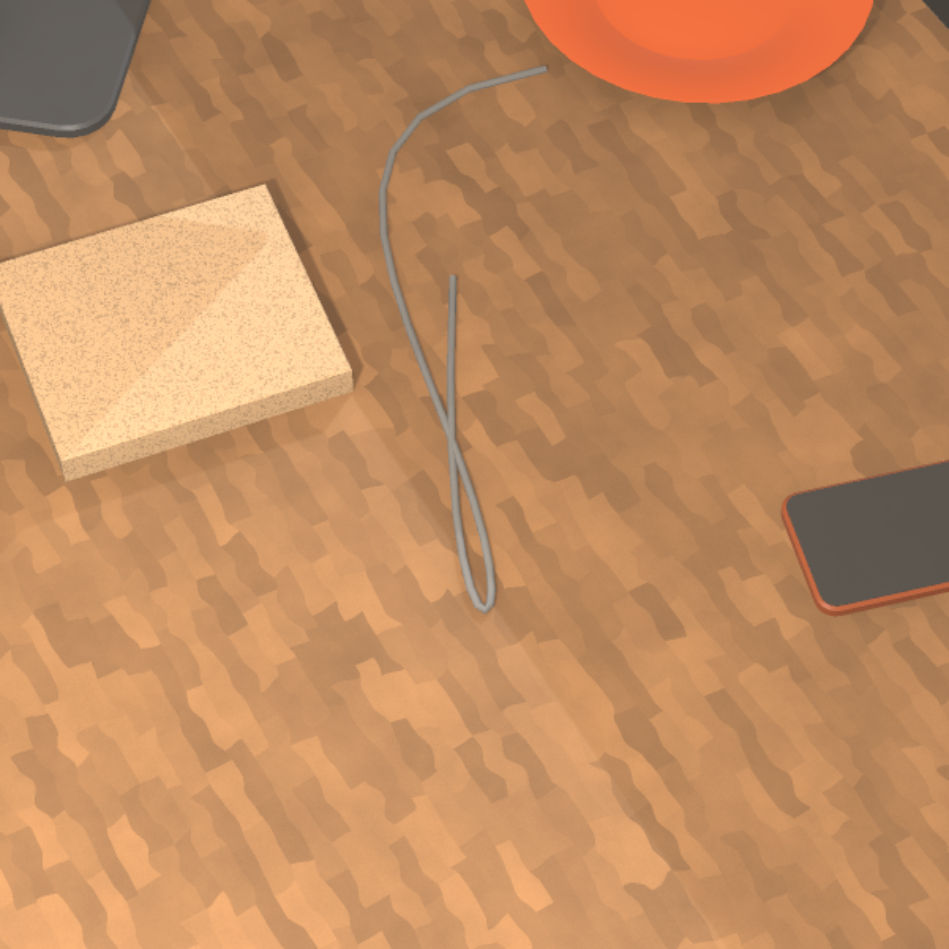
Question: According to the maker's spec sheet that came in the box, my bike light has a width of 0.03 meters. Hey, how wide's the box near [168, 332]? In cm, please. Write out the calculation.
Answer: Distance ≈ 133.7 cm
Edges: (23, 375), (311, 284)
Size in the image = √((311 − 23)² + (375 − 284)²) = 302 px
Focal length ≈ 2560 px
Physical size = distance × size in the image ÷ focal length = 133.7 × 302 ÷ 2560 = 15.8 cm
